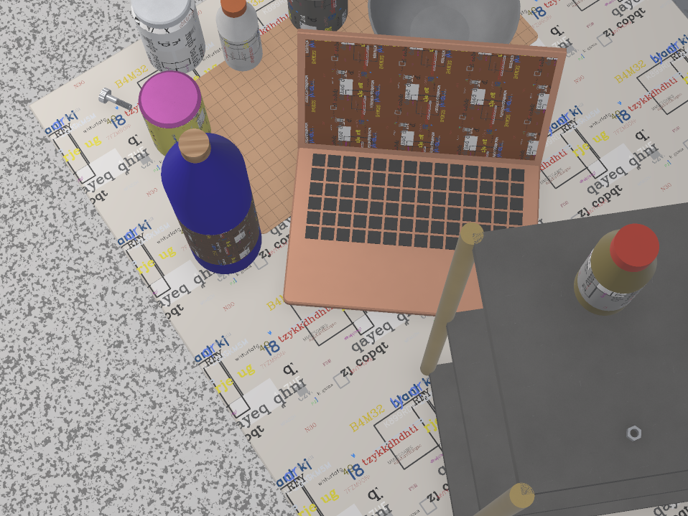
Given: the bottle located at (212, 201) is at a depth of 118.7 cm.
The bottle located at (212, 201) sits 118.7 cm from the camera.
